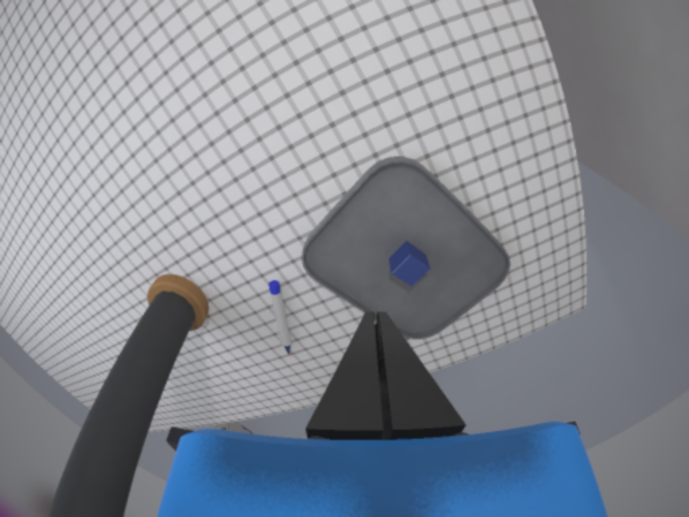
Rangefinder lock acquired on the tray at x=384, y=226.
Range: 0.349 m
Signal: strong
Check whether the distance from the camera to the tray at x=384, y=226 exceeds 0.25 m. yep
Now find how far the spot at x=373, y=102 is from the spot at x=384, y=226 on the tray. 0.13 m
